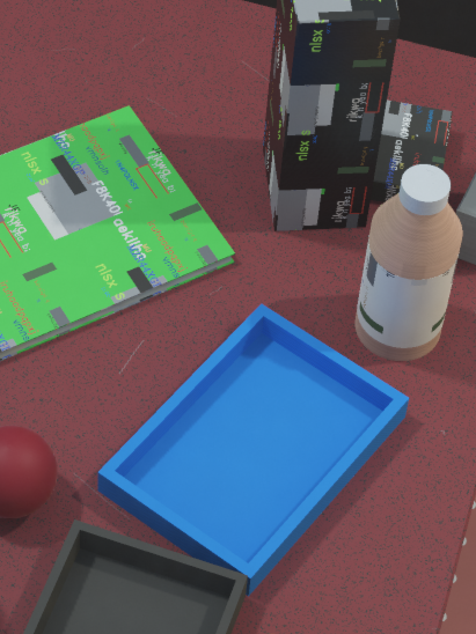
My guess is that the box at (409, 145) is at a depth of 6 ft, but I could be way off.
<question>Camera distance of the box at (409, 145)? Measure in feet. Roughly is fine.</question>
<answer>Close to 5 ft.</answer>
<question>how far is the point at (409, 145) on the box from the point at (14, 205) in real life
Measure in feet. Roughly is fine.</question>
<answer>I get 1 ft.</answer>
